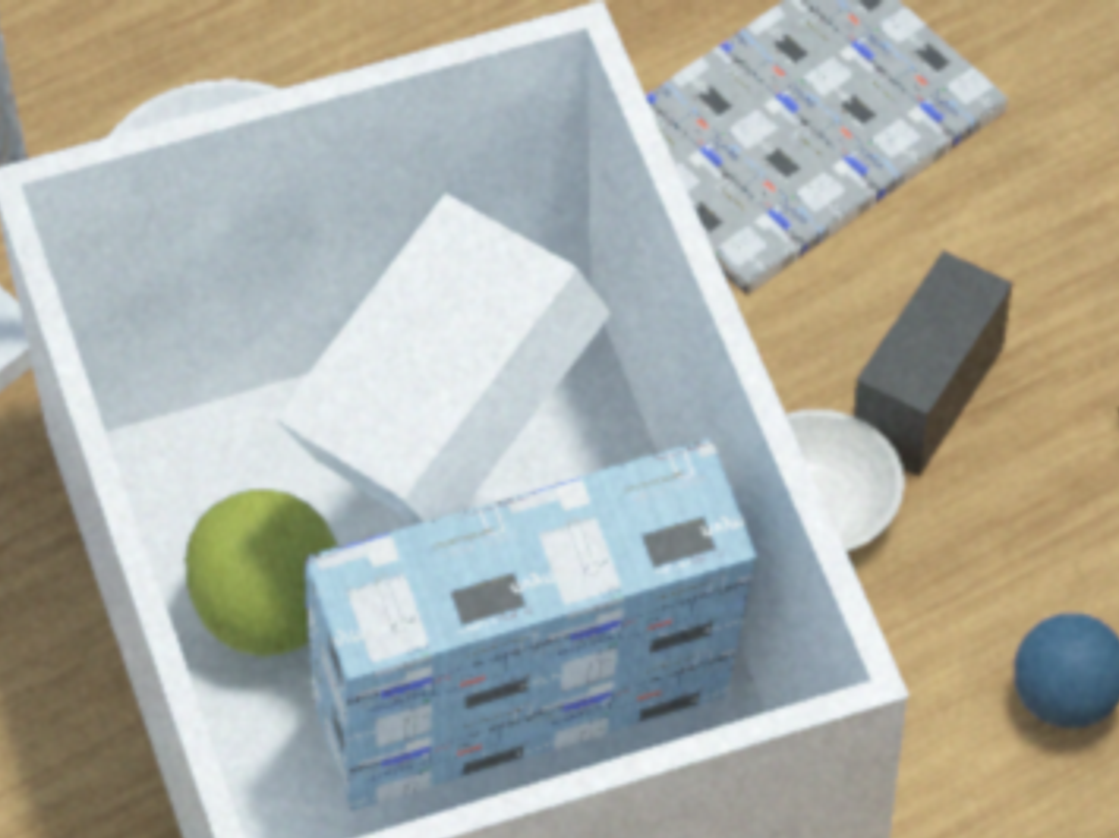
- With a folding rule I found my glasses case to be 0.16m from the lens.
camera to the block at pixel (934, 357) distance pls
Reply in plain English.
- The range from the camera to the block at pixel (934, 357) is 2.04m.
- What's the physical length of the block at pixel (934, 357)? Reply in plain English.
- The true length of the block at pixel (934, 357), not its pixel size, is 0.1m.
